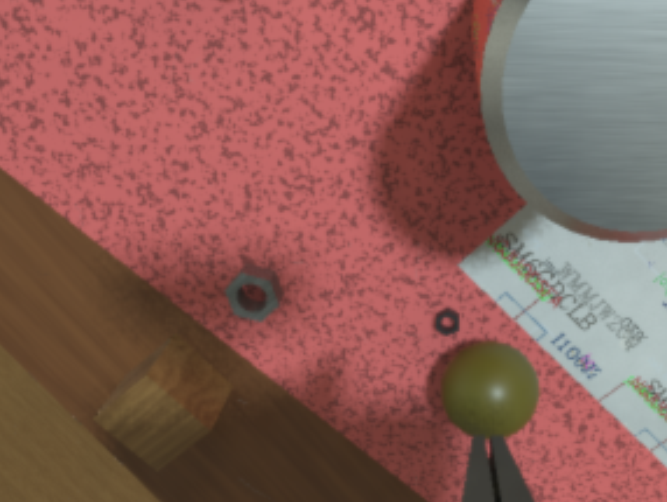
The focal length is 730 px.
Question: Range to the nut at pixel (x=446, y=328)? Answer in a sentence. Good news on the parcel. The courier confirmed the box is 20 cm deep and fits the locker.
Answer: The nut at pixel (x=446, y=328) sits 29.6 cm from the camera.

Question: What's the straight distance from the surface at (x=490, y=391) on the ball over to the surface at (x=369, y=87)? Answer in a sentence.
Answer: The Euclidean distance from the surface at (x=490, y=391) on the ball to the surface at (x=369, y=87) measures 11.8 cm.

